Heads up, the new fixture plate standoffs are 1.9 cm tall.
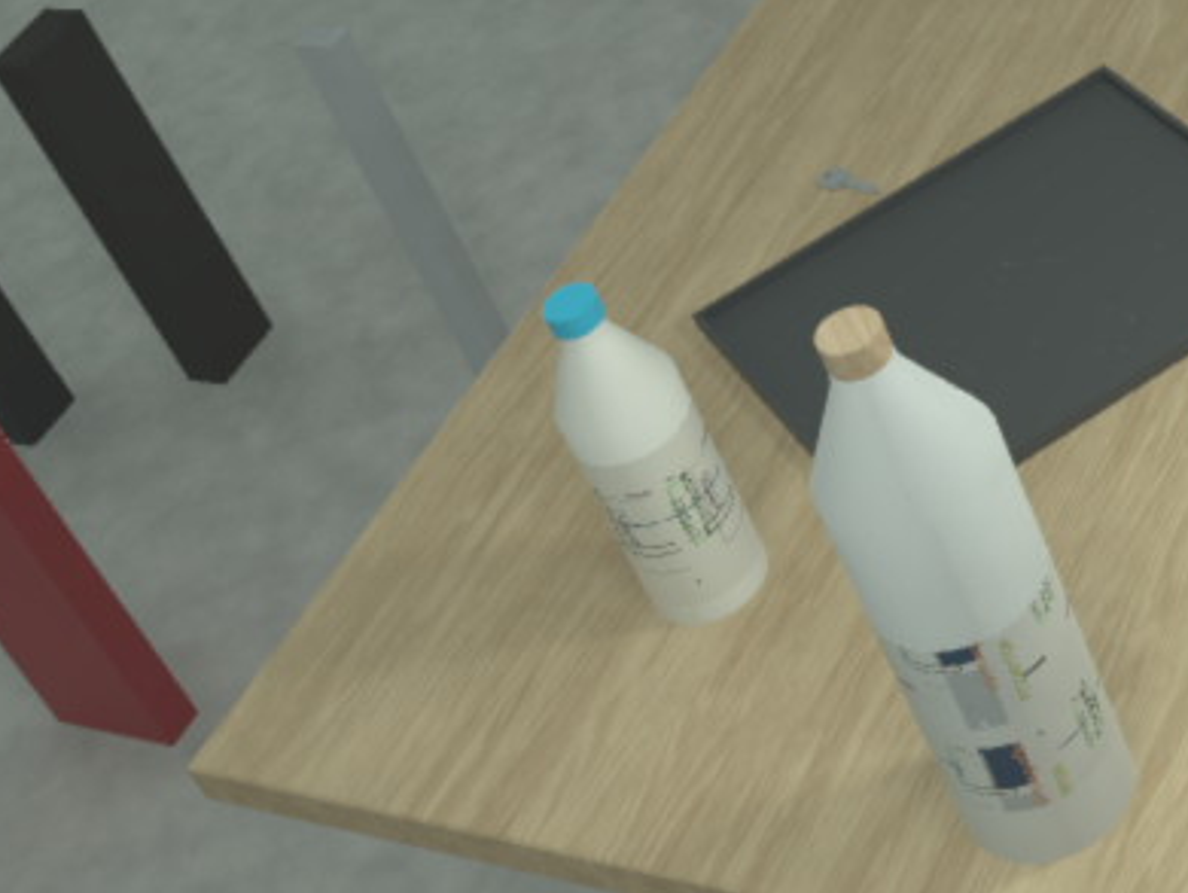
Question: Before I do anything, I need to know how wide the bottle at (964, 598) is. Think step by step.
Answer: Depth: about 121.4 cm
Edge pixels: (869, 619), (1043, 546)
Size in pixels = sqrt((1043 - 869)^2 + (619 - 546)^2) = 189 px
Focal length: about 2720 px
Physical size = depth * size in pixels / focal length = 121.4 * 189 / 2720 = 8.4 cm
